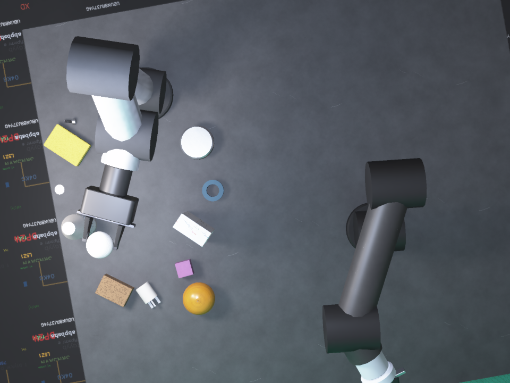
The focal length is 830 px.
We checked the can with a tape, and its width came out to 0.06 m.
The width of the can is 0.06 m.
